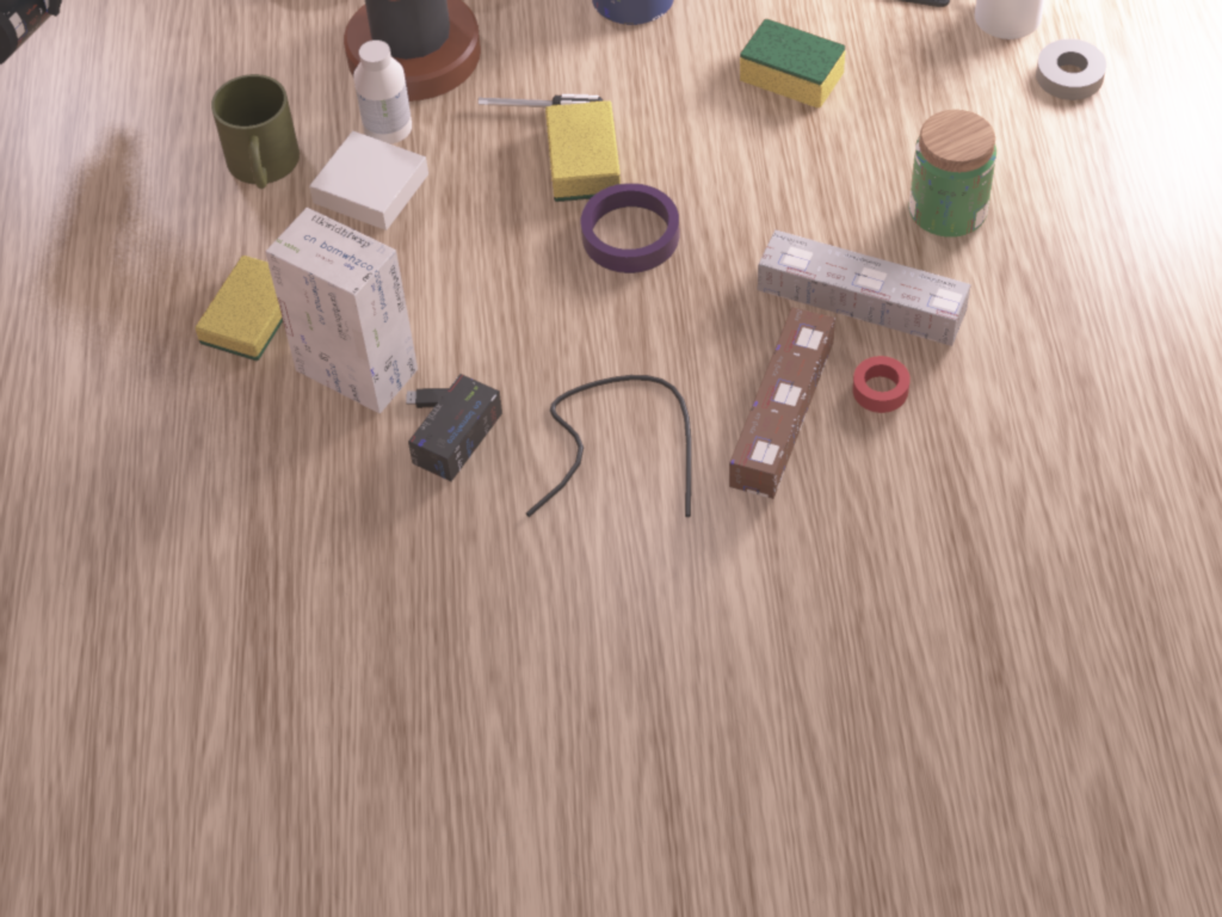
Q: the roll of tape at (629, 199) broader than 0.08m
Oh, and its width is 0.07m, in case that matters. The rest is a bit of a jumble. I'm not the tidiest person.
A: No
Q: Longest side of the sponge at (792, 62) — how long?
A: 0.08m
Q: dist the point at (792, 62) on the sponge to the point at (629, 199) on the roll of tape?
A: 0.17m
